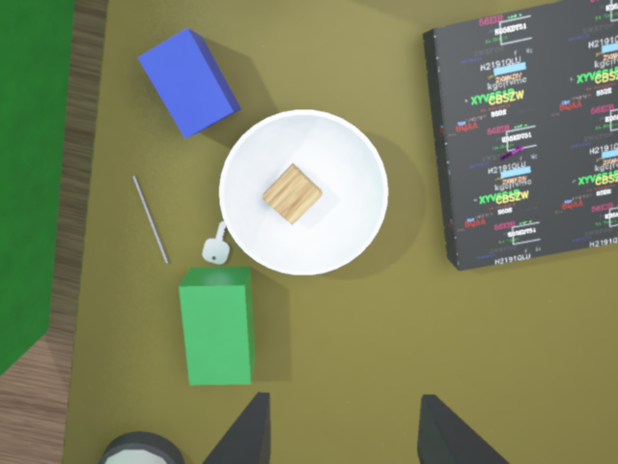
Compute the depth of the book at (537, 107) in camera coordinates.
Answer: 0.35 metres.
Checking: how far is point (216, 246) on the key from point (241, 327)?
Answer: 0.077 metres.
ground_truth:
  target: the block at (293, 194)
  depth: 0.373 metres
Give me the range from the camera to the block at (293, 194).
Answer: 0.373 metres.
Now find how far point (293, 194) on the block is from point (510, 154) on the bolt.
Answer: 0.176 metres.
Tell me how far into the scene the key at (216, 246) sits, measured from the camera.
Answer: 0.409 metres.
